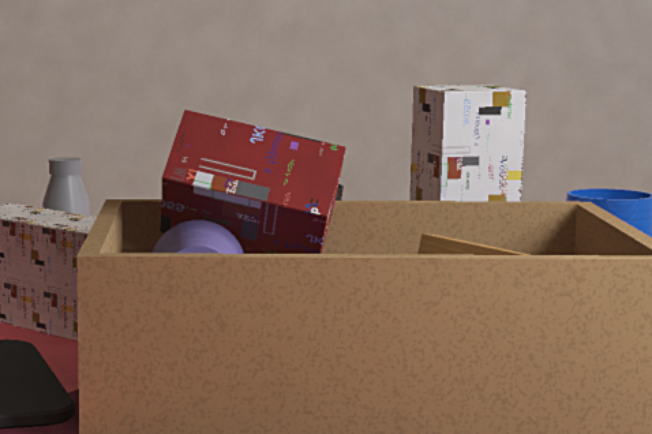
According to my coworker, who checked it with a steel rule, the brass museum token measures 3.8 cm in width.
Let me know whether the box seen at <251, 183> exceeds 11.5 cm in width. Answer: no
